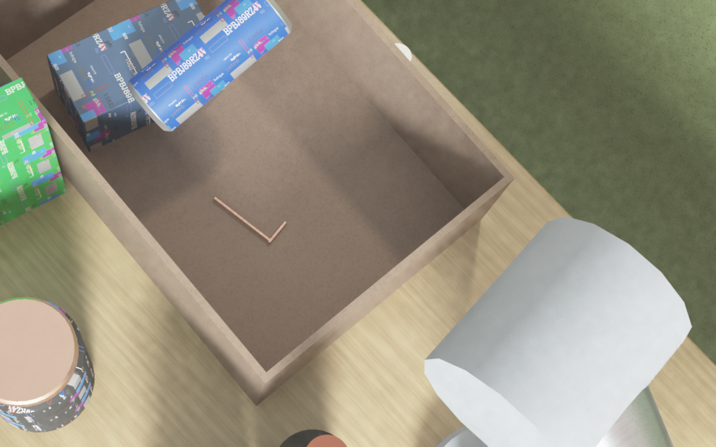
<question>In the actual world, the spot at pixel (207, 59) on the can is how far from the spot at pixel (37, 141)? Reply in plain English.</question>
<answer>I'd say 14.7 cm.</answer>
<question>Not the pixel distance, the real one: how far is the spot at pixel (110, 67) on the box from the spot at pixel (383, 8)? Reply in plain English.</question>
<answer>About 82.5 cm apart.</answer>
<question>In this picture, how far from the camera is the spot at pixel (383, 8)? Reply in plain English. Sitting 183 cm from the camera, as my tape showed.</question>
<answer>183 cm.</answer>
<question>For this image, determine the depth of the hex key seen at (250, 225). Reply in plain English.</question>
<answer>It's 110.2 cm away.</answer>
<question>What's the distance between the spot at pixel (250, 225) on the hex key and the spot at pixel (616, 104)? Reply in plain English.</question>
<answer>Straight line: 59.6 cm.</answer>
